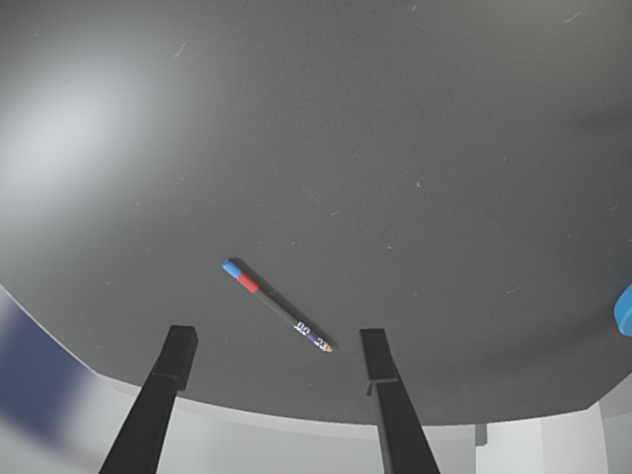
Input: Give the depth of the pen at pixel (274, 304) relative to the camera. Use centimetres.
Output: Roughly 26.9 centimeters
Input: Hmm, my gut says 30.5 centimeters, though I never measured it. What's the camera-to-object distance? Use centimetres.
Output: Roughly 26.9 centimeters
